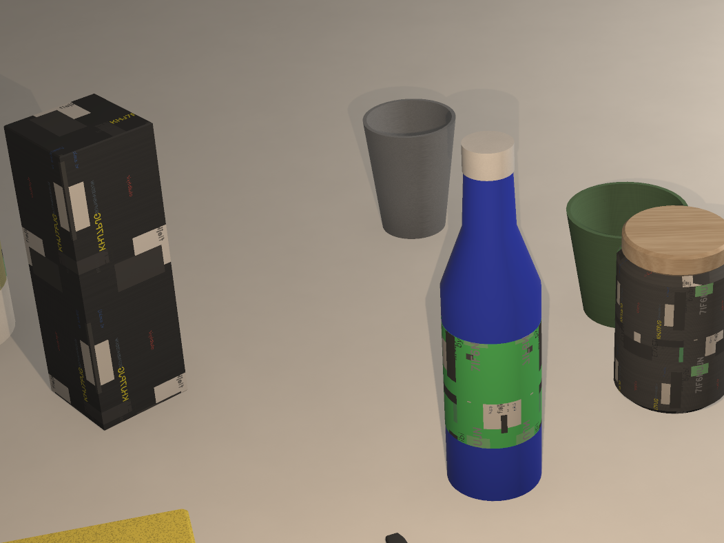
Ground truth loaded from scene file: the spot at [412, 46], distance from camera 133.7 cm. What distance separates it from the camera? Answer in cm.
133.7 cm
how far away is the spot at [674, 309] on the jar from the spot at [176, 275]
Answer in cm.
33.9 cm
